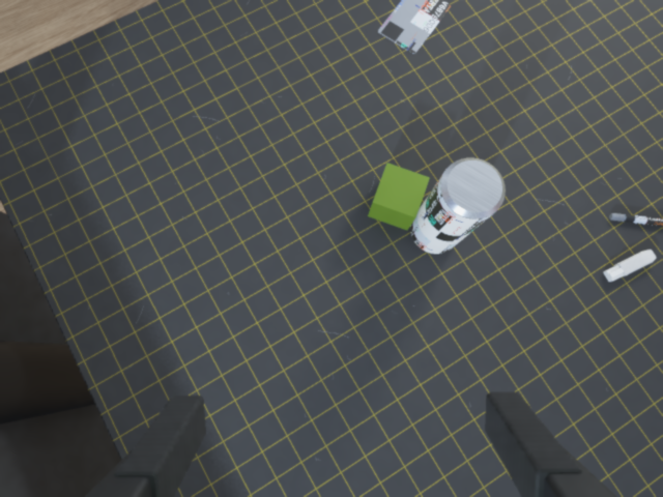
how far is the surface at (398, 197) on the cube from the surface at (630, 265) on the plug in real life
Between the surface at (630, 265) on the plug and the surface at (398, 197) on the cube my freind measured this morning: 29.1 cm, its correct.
29.1 cm

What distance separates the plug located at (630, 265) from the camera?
54 cm

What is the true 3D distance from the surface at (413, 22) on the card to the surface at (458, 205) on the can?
34.8 cm

